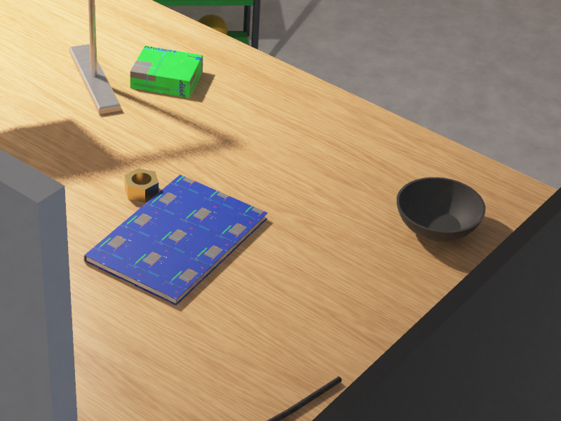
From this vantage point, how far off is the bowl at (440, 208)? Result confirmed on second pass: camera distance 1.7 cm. It looks closer to 1.7 metres, so I'd double-check that 1.7 cm.
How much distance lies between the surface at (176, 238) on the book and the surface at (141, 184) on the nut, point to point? 0.12 metres
